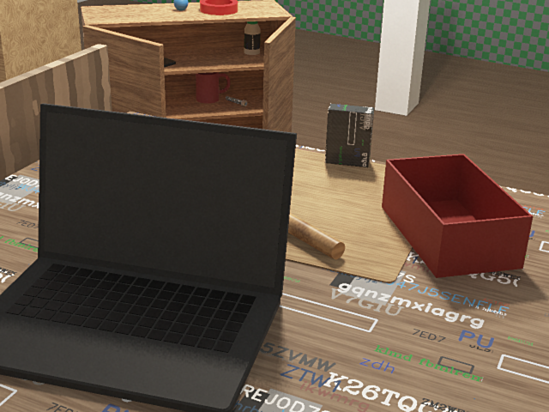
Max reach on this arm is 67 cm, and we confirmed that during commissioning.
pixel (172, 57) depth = 227.9 cm
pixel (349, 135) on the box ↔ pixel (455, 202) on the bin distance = 20.9 cm
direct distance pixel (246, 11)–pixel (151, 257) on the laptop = 136.9 cm
